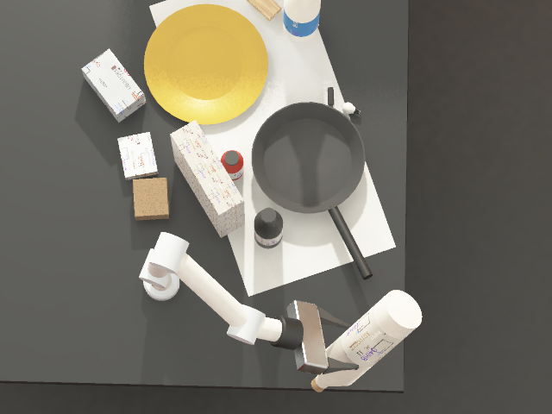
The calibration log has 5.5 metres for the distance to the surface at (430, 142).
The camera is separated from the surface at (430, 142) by 5.5 metres.
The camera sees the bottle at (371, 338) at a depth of 4.4 metres.
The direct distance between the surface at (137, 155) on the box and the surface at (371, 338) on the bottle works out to 0.7 metres.
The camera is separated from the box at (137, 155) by 4.7 metres.
